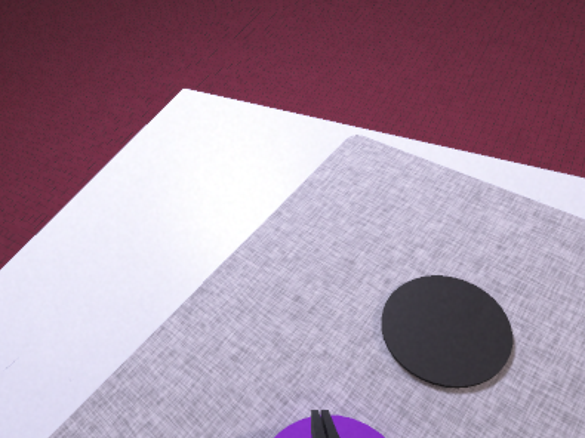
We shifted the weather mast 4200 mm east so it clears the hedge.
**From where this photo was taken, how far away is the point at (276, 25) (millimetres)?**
2483

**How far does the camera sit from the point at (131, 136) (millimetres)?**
1978

